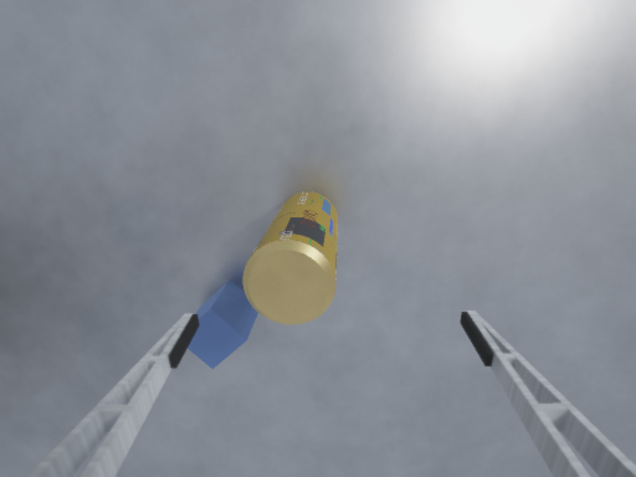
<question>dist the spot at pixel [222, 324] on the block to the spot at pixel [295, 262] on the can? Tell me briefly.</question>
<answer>Roughly 5.5 inches in a straight line.</answer>
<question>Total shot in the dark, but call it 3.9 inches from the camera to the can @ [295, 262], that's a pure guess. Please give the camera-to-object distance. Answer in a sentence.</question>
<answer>I'd estimate 7.7 inches.</answer>
